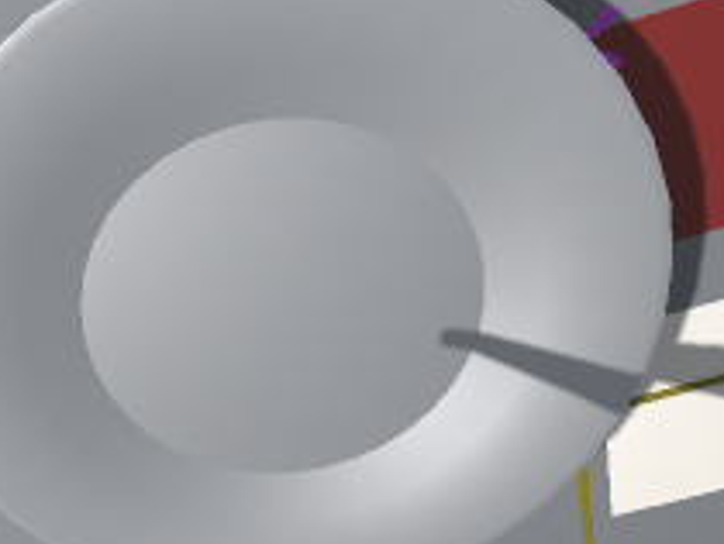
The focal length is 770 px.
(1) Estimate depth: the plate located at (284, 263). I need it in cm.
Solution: About 21.2 cm.
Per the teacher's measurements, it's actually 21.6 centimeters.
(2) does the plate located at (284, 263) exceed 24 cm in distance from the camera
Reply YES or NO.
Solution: NO.
